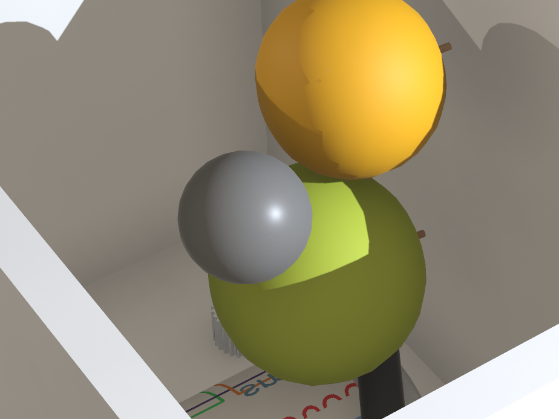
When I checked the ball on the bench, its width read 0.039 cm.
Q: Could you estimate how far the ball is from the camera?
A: approximately 0.559 m
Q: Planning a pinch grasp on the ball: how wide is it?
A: About 0.039 m, going by the photo. Is 0.039 cm a typo?
